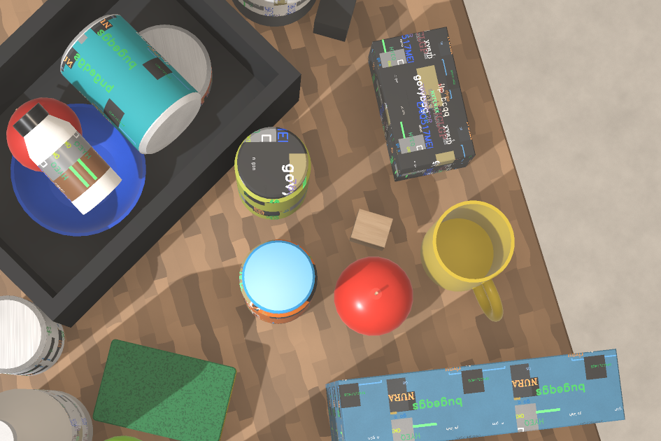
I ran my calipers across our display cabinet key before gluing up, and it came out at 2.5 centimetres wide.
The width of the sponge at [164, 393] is 7.4 centimetres.
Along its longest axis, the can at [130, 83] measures 12.3 centimetres.
